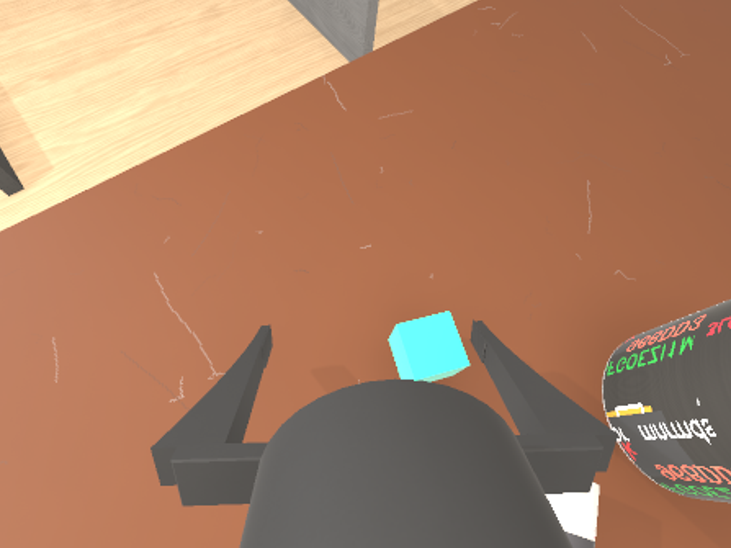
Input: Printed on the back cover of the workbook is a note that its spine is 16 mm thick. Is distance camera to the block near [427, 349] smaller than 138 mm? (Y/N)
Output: N.
